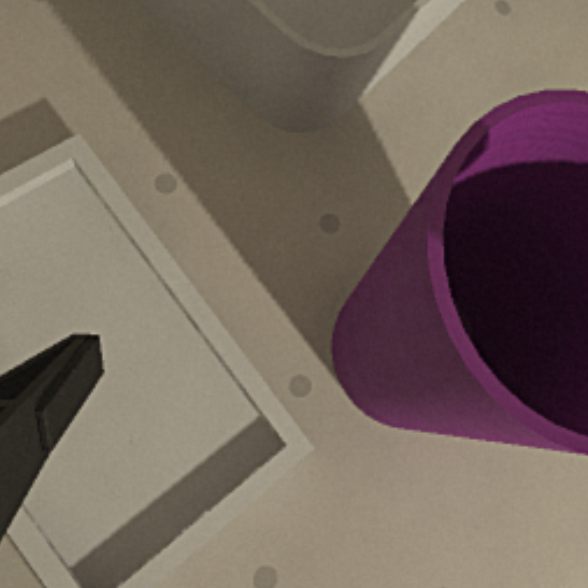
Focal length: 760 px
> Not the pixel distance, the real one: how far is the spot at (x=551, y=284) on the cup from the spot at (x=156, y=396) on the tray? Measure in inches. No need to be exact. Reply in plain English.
About 5 in.
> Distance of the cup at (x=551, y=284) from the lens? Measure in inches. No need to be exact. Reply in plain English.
About 8 in.
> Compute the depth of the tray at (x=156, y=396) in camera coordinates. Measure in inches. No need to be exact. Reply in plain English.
The tray at (x=156, y=396) sits about 9 in away.
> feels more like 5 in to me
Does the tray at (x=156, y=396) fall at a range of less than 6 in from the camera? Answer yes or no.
No.
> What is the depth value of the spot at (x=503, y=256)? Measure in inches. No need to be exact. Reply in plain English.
About 8 in from the camera.
